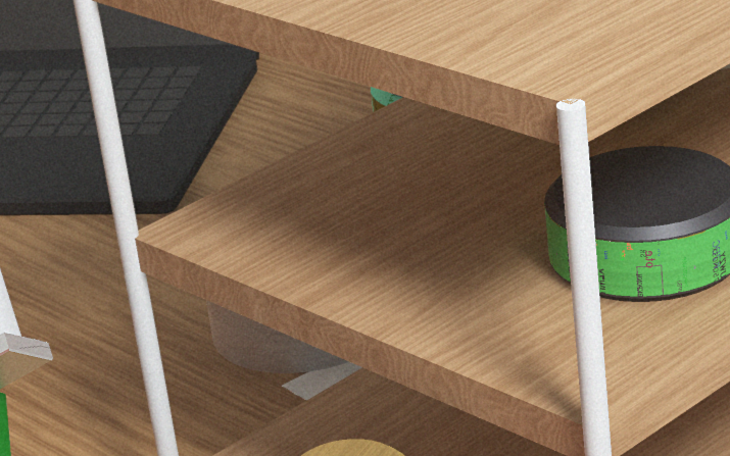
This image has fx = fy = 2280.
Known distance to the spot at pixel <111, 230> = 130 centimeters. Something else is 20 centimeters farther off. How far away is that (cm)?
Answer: That comes to 150 centimeters.
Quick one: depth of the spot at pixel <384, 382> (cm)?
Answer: The camera is 108.4 centimeters from the spot at pixel <384, 382>.
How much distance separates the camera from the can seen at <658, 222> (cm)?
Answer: 85.8 centimeters.
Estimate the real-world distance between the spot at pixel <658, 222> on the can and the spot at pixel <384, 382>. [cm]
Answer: I get 25.8 centimeters.
